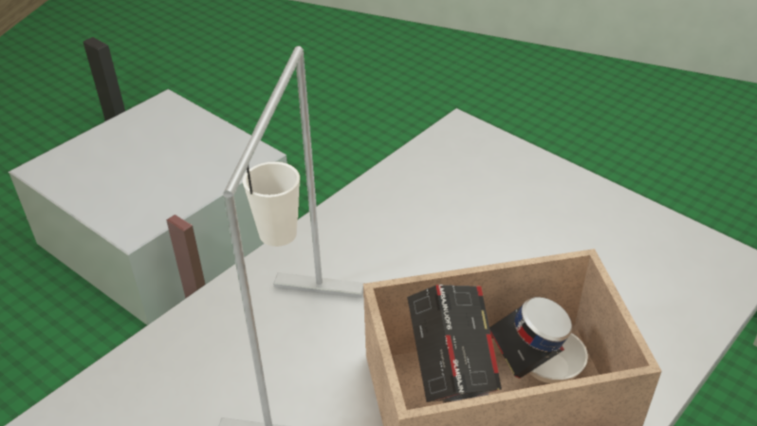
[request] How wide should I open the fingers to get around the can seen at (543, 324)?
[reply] About 3.2 in
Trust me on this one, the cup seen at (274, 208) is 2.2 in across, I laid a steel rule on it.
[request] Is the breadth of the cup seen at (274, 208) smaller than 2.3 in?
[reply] Yes
